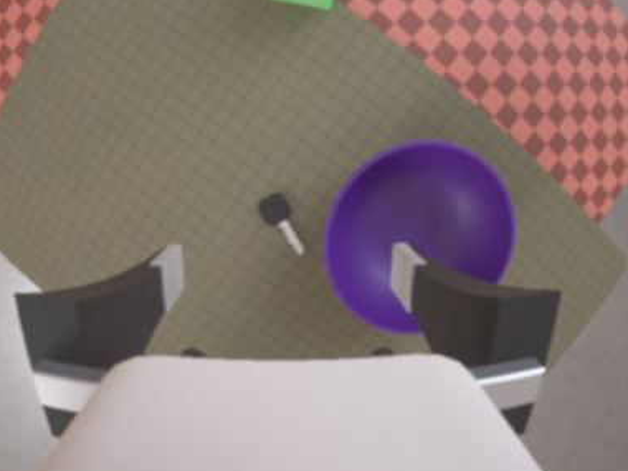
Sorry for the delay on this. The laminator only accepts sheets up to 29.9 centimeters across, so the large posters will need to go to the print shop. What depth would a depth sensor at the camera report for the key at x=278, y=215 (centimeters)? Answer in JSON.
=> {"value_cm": 31.4}
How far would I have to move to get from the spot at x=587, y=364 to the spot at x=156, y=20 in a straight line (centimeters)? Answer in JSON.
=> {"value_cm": 148.4}
